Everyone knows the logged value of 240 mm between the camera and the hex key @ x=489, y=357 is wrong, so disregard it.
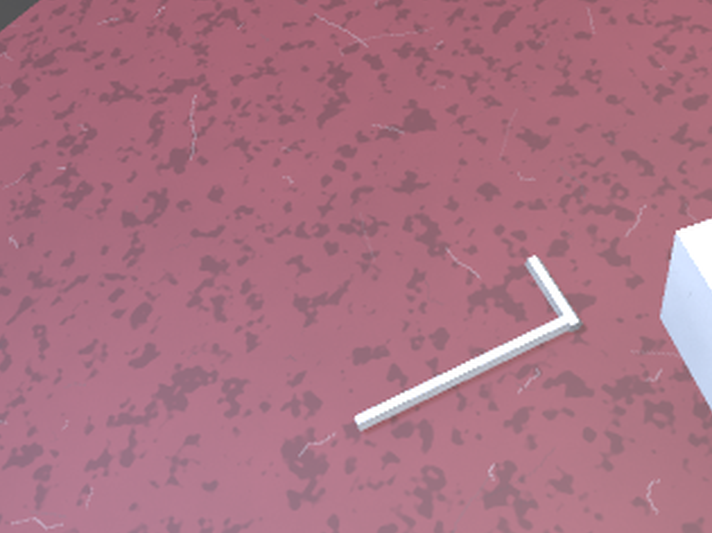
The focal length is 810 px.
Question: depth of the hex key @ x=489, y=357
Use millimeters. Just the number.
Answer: 215

